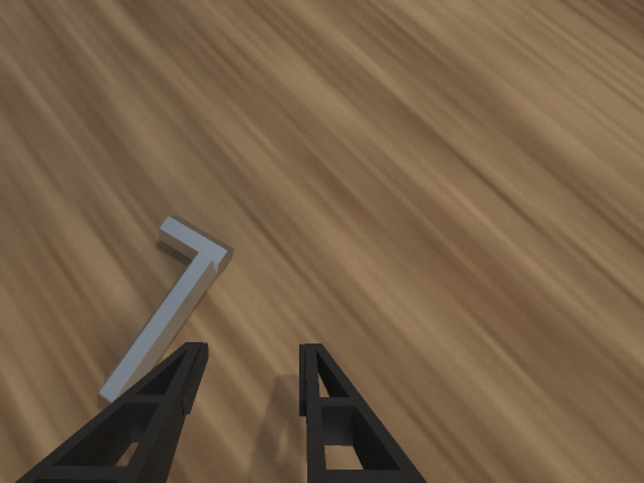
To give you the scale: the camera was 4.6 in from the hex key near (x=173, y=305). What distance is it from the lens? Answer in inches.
4.6 in
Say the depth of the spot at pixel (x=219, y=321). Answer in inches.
Roughly 4.9 in
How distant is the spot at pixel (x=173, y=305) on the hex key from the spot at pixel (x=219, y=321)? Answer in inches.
Roughly 0.5 in
